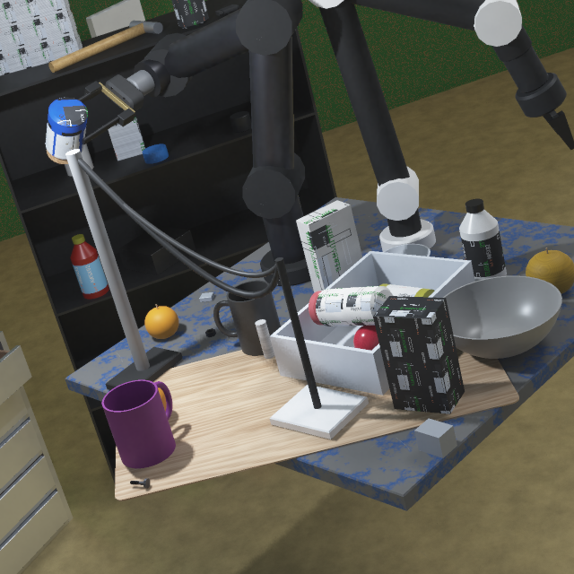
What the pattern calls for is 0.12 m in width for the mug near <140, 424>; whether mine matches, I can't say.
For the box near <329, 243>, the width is 0.1 m.
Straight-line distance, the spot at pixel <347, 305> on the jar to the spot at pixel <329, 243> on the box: 0.22 m.
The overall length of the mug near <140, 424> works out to 0.14 m.
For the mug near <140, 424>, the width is 0.09 m.
